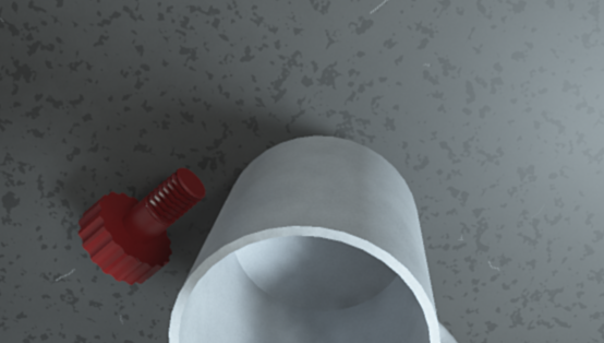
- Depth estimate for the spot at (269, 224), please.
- roughly 7.8 inches
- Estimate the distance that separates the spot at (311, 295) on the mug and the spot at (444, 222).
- roughly 2.7 inches
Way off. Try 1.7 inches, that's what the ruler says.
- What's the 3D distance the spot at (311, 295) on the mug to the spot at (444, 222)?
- 1.7 inches
